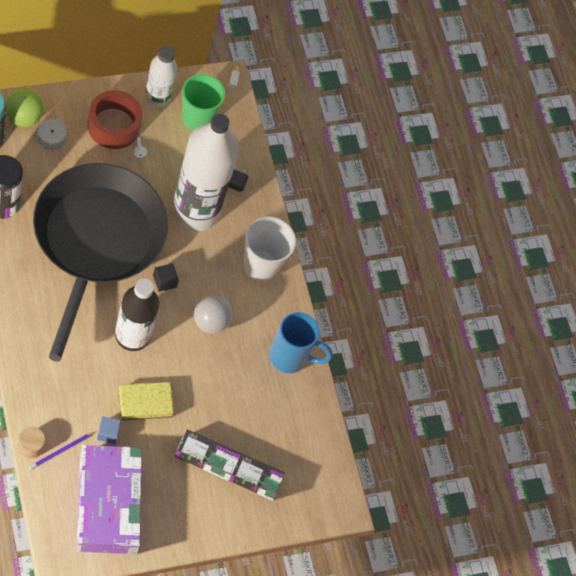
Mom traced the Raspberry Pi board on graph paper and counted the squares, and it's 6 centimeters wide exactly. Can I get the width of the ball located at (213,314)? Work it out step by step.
Distance ≈ 294.1 cm
Endpoints: (194, 314), (232, 314)
Size in the image = 232 - 194 = 38 px
Focal length ≈ 1690 px
Physical size = distance × size in the image / focal length = 294.1 × 38 / 1690 = 6.6 cm
